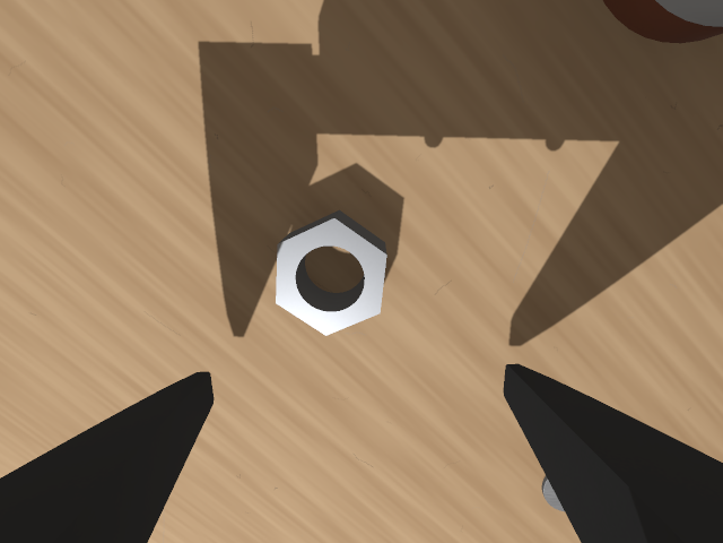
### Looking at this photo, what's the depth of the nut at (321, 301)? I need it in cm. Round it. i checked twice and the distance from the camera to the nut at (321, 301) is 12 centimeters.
The distance from the camera to the nut at (321, 301) is 12 centimeters.

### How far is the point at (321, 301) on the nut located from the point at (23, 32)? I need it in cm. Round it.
Measured point to point, the point at (321, 301) on the nut and the point at (23, 32) are 11 centimeters apart.

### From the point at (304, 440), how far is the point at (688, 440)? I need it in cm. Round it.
A string stretched from the point at (304, 440) to the point at (688, 440) would measure 14 centimeters.

